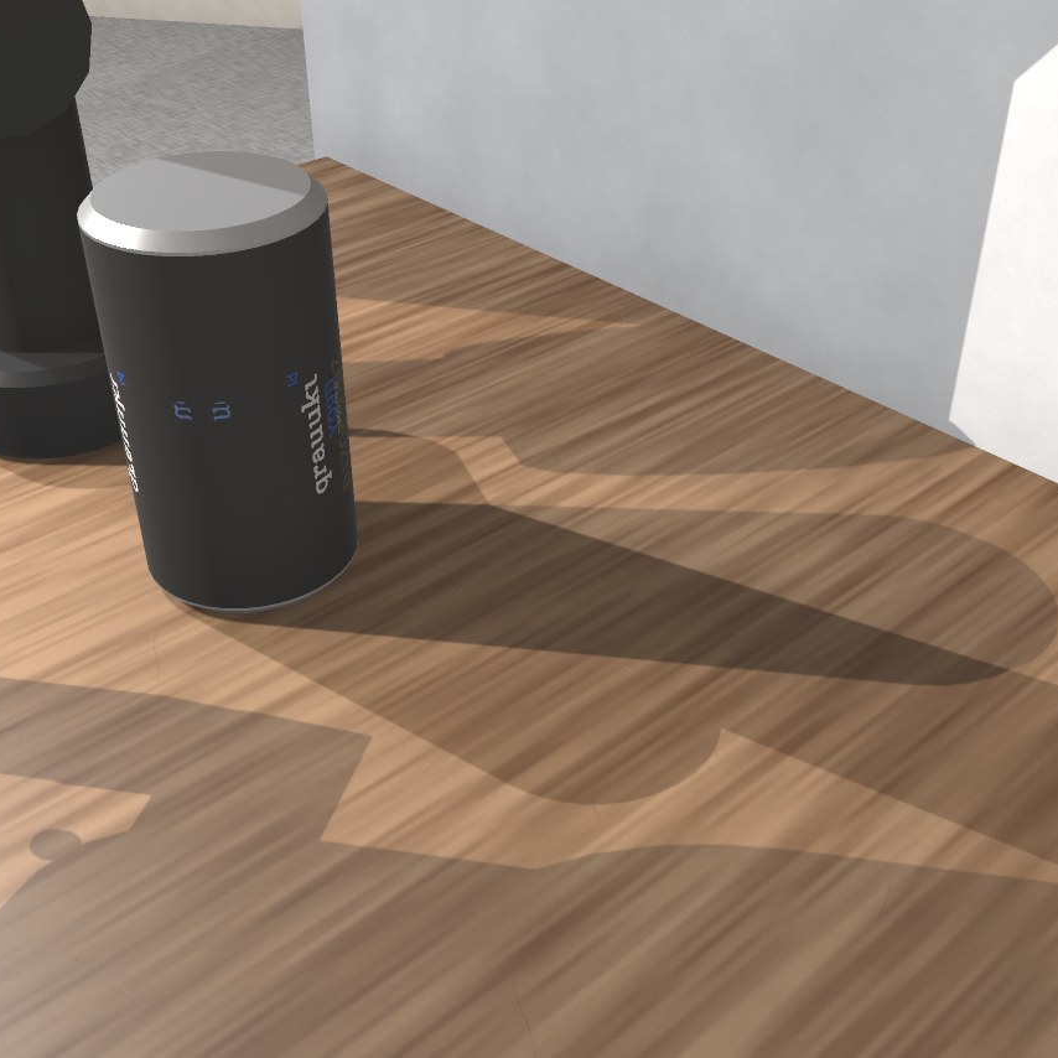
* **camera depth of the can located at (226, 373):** 14 inches
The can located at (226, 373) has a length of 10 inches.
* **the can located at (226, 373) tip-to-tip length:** 10 inches
